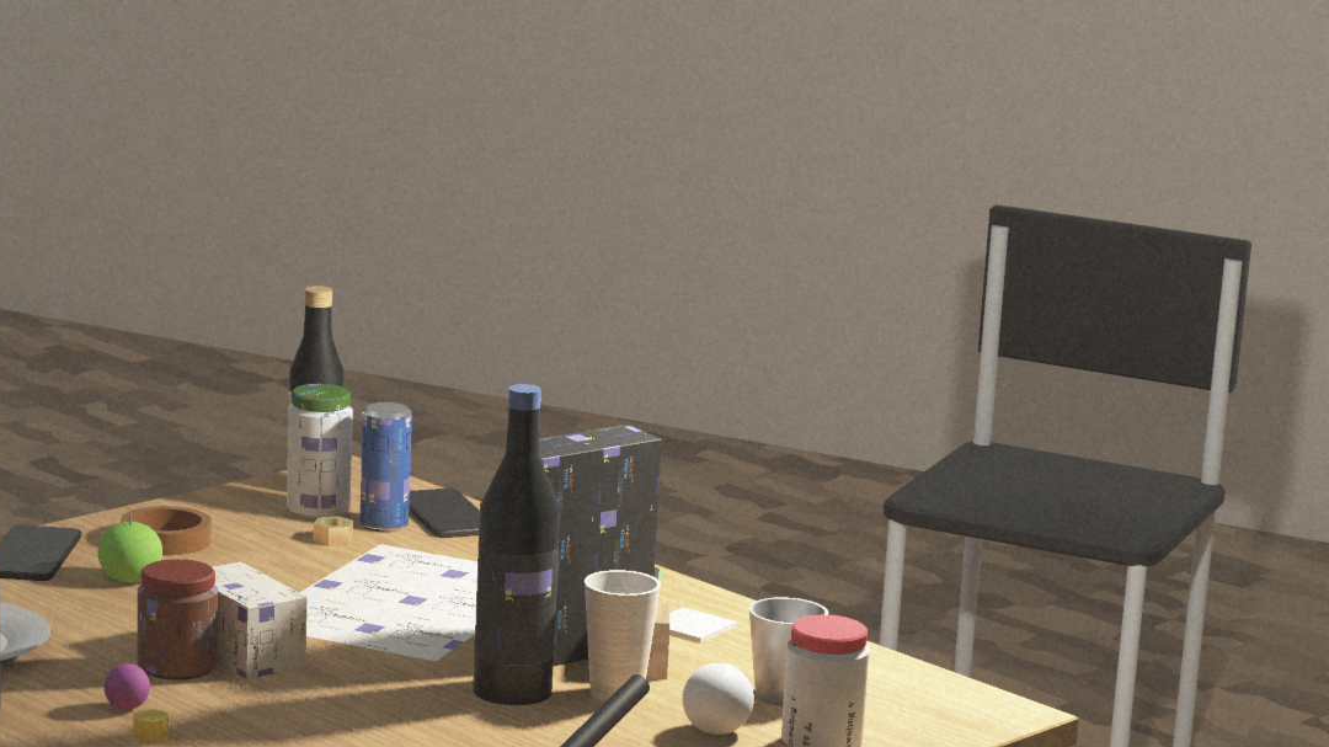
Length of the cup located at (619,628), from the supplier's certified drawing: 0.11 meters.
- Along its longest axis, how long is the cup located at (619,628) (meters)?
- 0.11 meters
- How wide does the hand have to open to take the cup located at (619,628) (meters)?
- 0.06 meters
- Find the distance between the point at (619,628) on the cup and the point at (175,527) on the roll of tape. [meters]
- 0.69 meters
